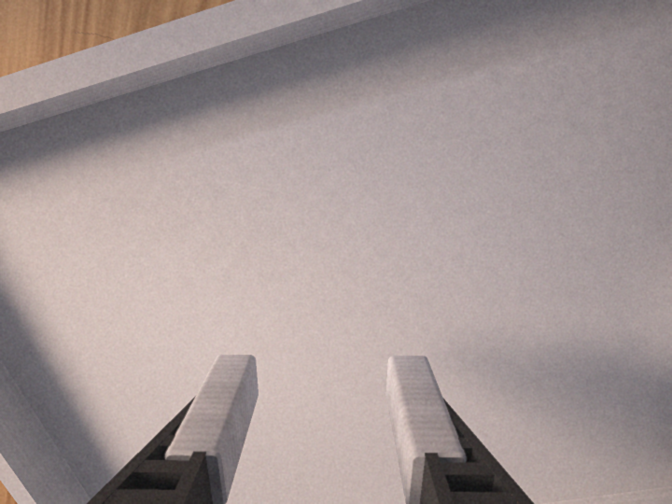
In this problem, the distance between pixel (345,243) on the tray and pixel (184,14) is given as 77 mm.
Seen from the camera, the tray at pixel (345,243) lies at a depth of 112 mm.
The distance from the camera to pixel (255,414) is 136 mm.
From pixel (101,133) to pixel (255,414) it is 109 mm.
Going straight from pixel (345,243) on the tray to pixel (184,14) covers 77 mm.
